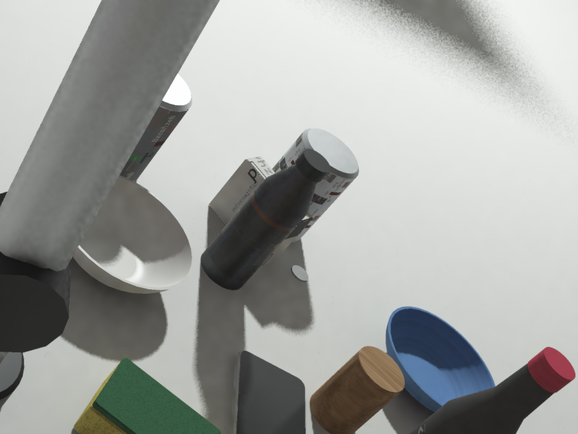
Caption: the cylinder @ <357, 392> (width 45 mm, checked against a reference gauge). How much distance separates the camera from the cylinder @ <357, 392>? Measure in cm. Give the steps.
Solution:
Actual span = 4.5 cm, as given
Edges: (337, 371), (376, 413)
Span in the image = √((376 - 337)² + (413 - 371)²) = 57 px
Focal length ≈ 1040 px
Distance from the camera = focal length × actual span / span in the image = 1040 × 4.5 / 57 = 82.1 cm
